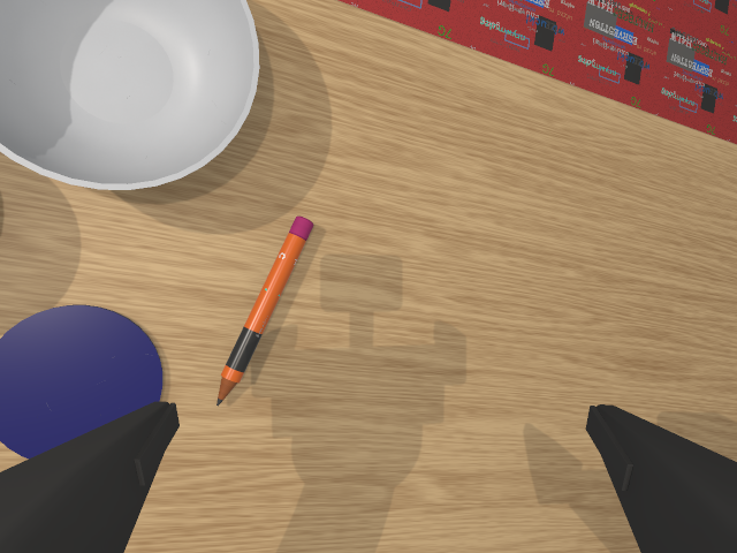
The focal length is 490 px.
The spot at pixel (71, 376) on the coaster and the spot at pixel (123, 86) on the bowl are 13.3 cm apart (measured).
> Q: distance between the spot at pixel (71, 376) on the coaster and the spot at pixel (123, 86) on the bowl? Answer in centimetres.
13.3 cm
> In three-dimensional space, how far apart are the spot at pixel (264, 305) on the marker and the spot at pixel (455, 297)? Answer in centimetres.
~11.4 cm
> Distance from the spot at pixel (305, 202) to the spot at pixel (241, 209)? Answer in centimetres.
~3.3 cm
